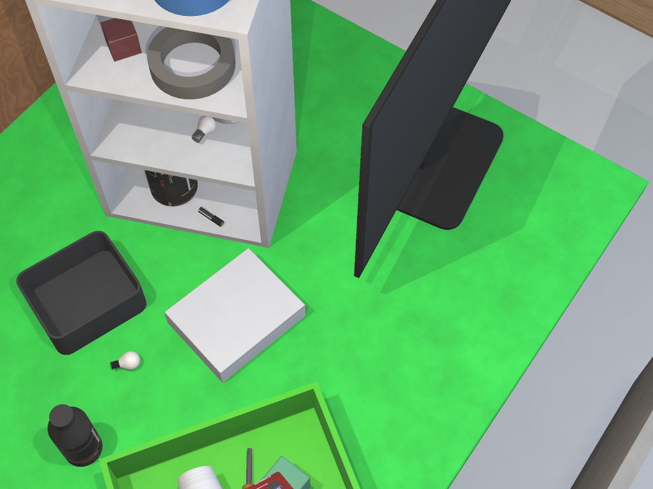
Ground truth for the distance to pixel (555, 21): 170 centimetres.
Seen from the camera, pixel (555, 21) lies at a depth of 170 centimetres.
